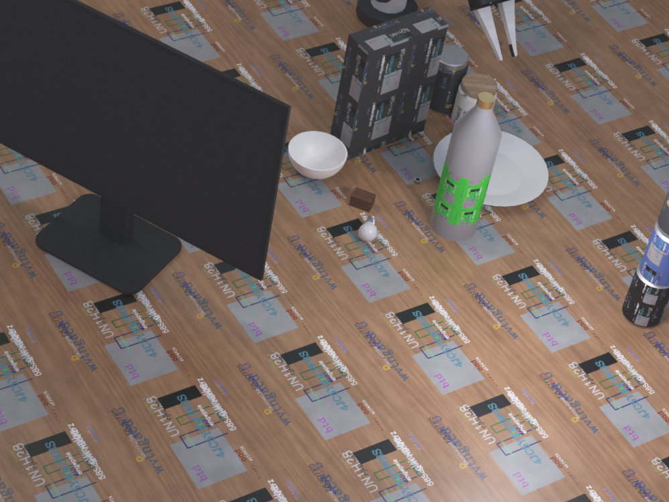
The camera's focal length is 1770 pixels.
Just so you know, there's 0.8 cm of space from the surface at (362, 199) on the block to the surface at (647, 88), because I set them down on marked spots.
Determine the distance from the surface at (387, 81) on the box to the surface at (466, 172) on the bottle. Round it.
0.3 m
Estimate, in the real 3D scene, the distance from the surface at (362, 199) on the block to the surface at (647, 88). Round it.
Roughly 0.8 m. The 0.8 cm figure must have the wrong number or unit.
